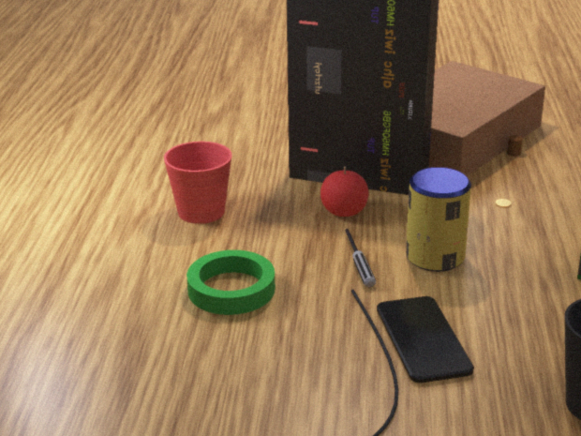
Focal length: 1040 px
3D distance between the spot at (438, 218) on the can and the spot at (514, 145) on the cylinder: 36 cm
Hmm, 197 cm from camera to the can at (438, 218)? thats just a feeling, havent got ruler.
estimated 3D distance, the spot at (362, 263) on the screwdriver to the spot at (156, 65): 78 cm
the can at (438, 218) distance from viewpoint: 123 cm
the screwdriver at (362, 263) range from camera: 127 cm
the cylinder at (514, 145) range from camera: 154 cm
